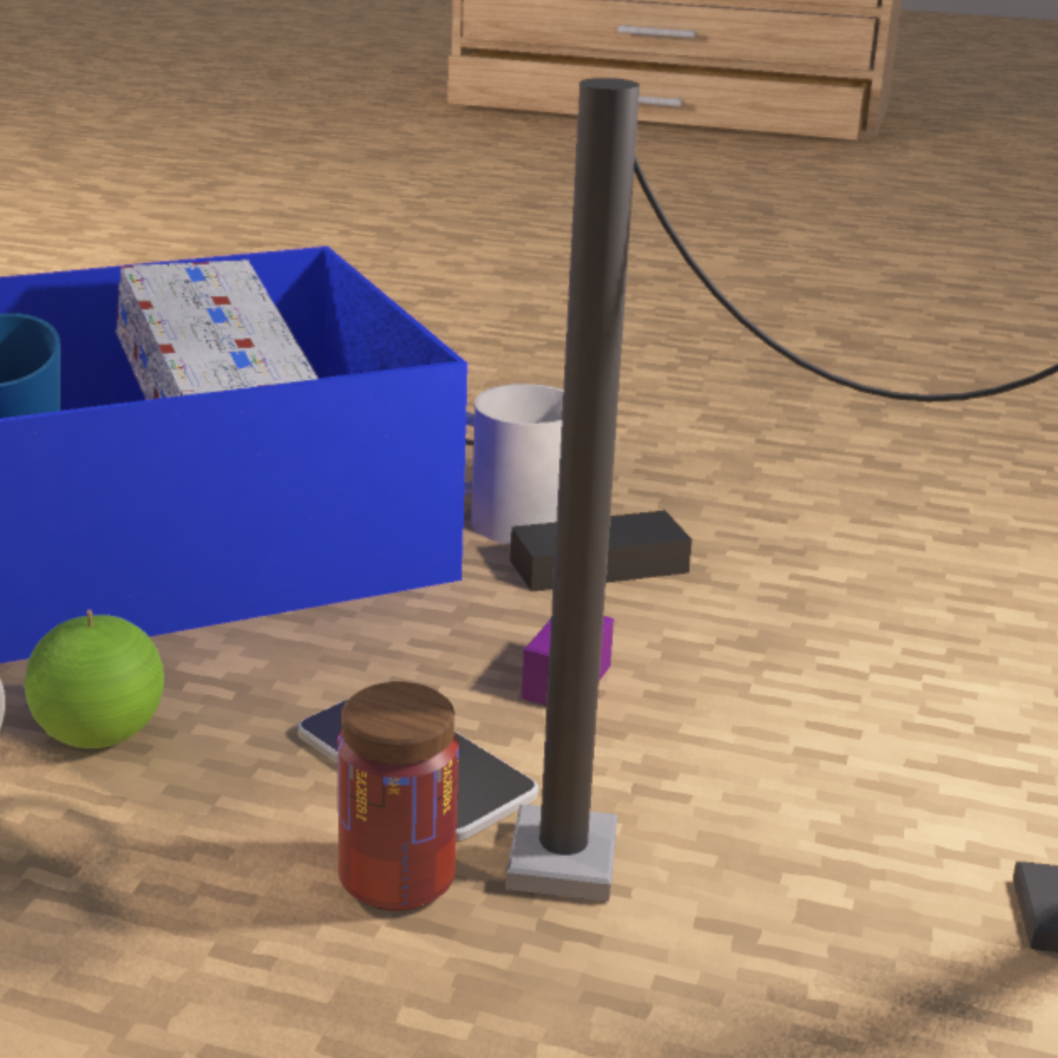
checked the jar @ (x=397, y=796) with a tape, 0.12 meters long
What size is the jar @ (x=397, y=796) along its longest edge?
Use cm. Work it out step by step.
True size = 12.0 cm (given)
There's nothing to calculate: the length is 12.0 cm.
